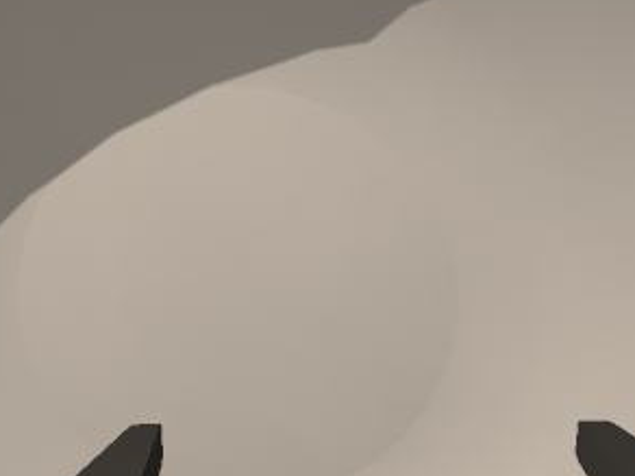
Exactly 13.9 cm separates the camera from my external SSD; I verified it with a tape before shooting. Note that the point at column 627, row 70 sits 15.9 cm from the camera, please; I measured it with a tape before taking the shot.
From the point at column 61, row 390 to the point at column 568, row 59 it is 12.3 cm.
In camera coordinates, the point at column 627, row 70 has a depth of 15.9 cm.
